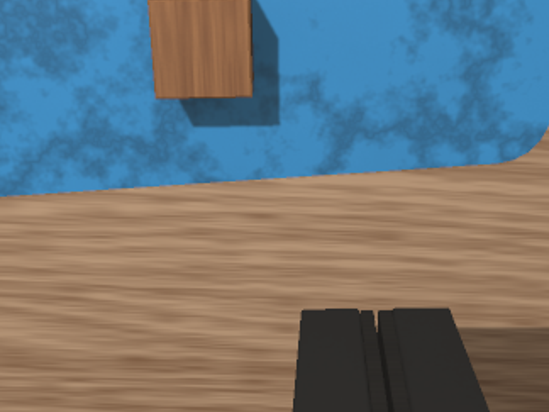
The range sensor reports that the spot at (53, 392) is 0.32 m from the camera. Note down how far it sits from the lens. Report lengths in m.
0.32
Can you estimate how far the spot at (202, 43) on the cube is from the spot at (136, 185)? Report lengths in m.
0.076
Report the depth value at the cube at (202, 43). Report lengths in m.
0.229
